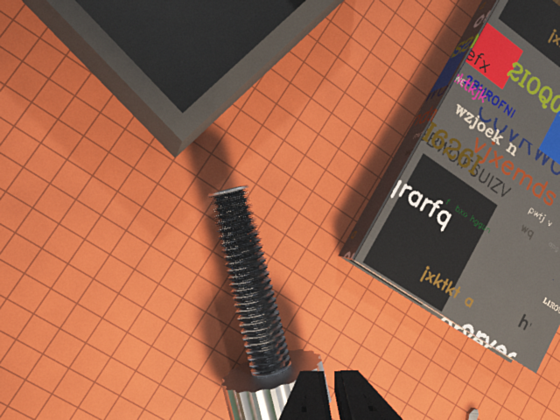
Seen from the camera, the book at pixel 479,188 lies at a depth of 27 cm.
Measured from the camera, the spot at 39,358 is 24 cm away.
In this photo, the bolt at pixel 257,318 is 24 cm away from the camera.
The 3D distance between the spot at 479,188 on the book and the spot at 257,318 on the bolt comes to 14 cm.
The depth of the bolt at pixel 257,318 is 24 cm.
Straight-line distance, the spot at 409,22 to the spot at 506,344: 19 cm.
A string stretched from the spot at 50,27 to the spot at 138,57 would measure 4 cm.
